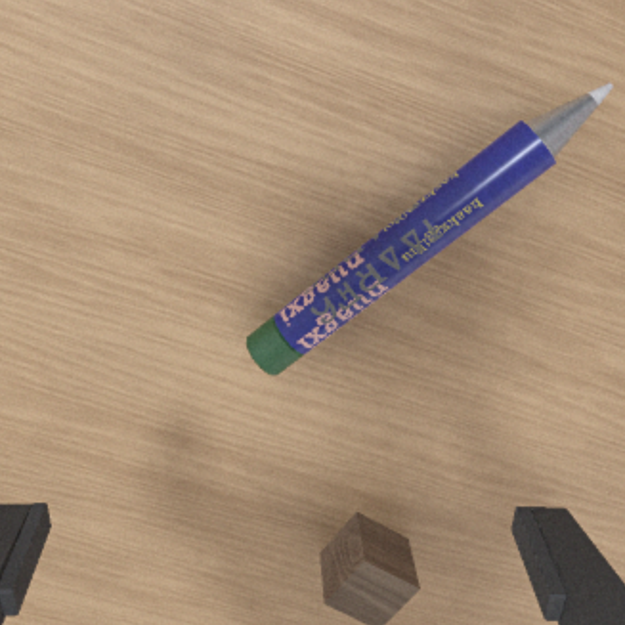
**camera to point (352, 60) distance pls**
21.9 centimeters

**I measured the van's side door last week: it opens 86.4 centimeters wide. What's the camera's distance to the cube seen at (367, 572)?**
27.7 centimeters

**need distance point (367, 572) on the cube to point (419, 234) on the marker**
13.2 centimeters

